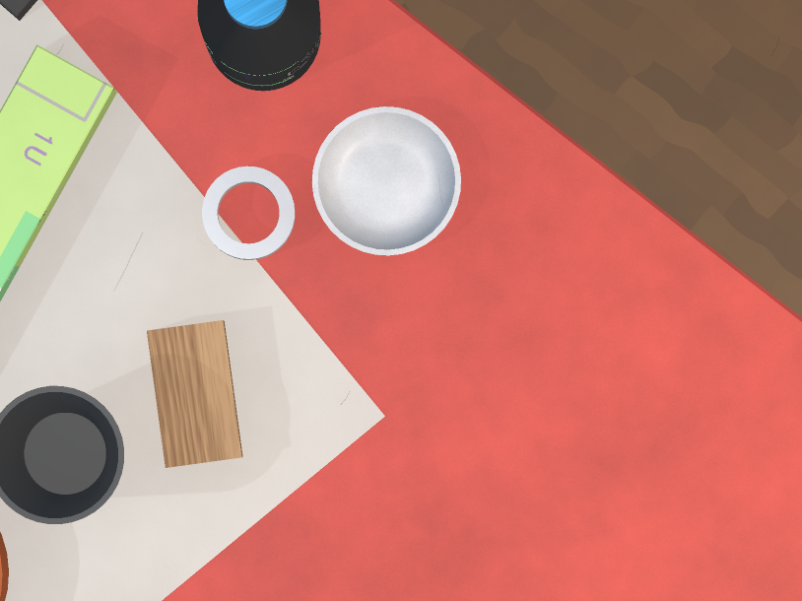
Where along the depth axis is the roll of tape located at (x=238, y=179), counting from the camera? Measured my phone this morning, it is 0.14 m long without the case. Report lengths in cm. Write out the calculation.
Real size: about 4.8 cm
Opposite edges: (202, 213), (295, 213)
Size in the image = 295 - 202 = 93 px
Focal length: about 4760 px
Distance = focal length * real size / size in the image = 4760 * 4.8 / 93 = 245.7 cm
